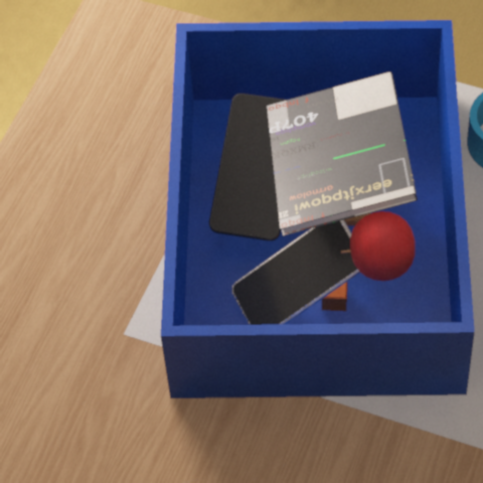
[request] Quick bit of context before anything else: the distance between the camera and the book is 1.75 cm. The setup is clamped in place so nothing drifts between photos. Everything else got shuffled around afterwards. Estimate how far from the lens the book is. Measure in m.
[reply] That 1.75 cm doesn't fit this picture. I'd estimate 1.75 metres.
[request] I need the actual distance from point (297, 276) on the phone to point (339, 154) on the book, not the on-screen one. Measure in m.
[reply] Approximately 0.13 metres
